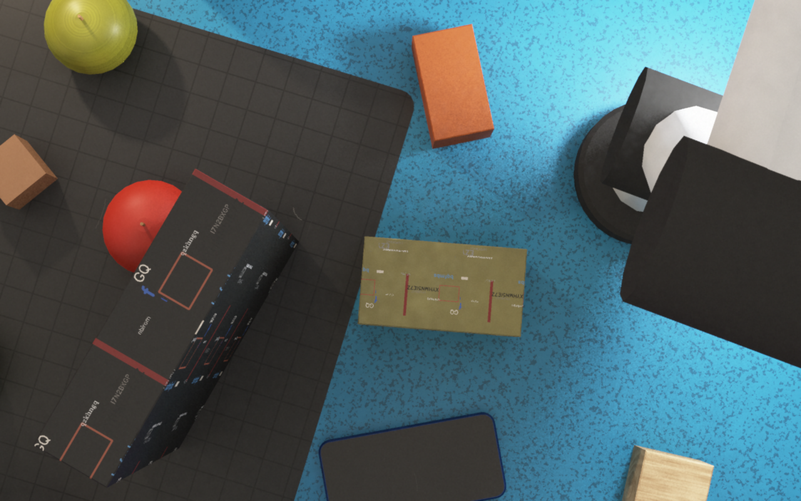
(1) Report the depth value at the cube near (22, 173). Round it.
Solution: 113cm
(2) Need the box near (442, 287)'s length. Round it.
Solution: 12cm
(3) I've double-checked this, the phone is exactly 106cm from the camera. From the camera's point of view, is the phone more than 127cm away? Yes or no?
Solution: no
